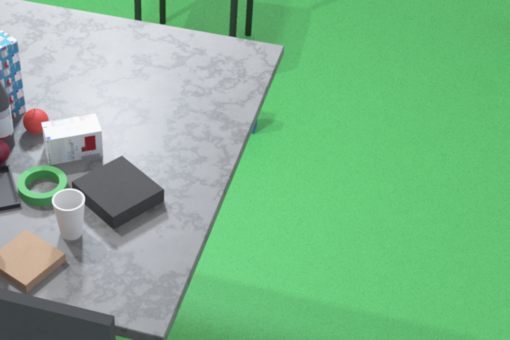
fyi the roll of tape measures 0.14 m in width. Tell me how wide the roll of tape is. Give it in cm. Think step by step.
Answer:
Real size ≈ 14.0 cm, as given
Answer: 14.0 cm
